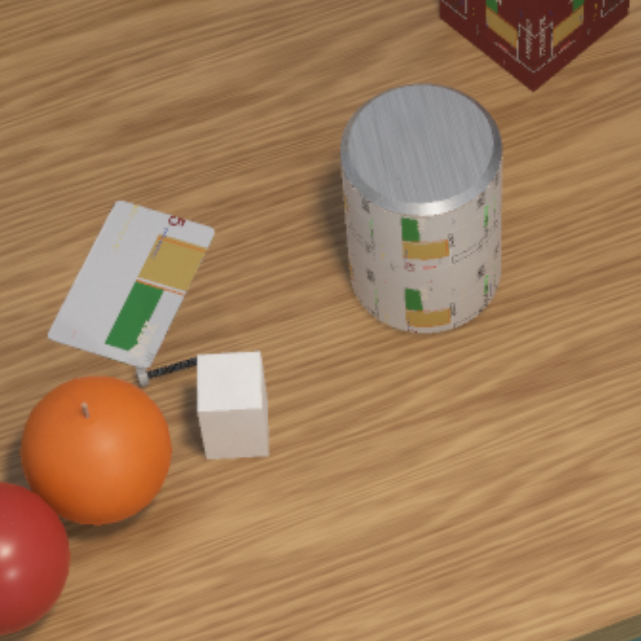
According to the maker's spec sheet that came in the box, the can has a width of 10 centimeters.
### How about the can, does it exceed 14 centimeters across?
No

